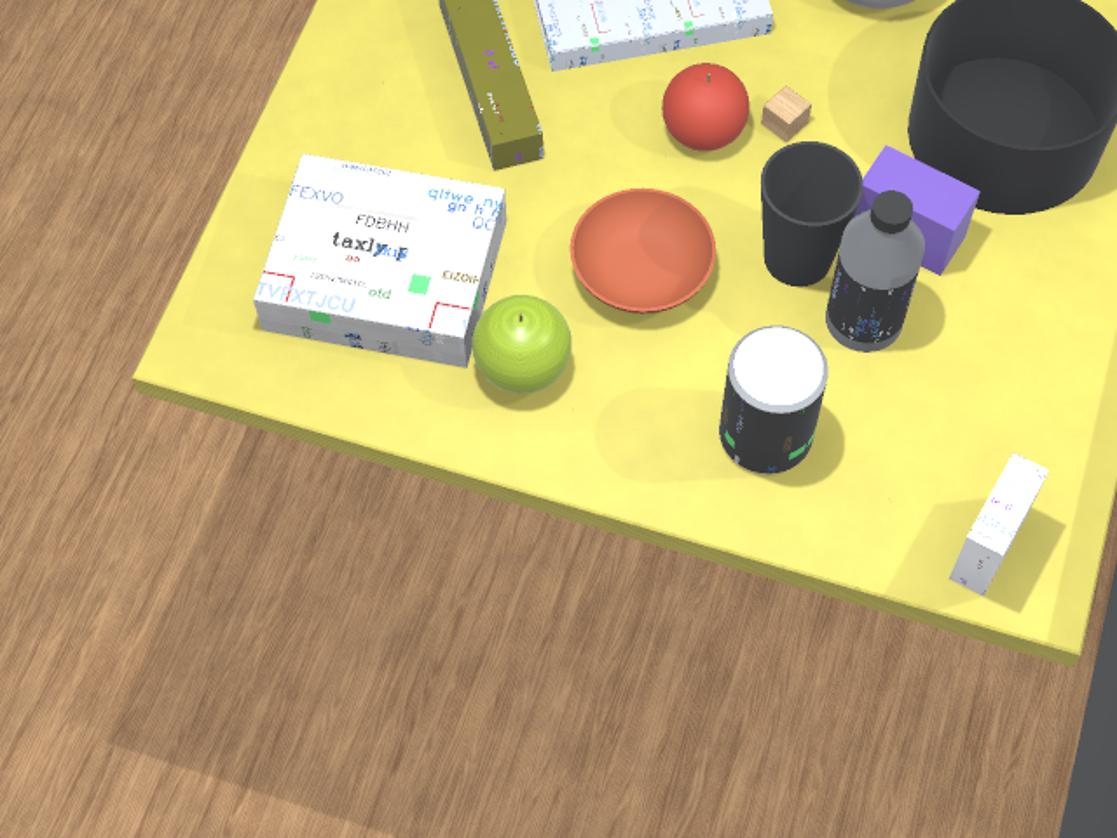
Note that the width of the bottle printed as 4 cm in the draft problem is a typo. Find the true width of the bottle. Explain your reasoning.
Depth ≈ 146.6 cm
Opposite edges: (839, 260), (914, 282)
Size in the image = √((914 − 839)² + (282 − 260)²) = 78 px
Focal length ≈ 1920 px
Real size = depth × size in the image ÷ focal length = 146.6 × 78 ÷ 1920 = 6.0 cm
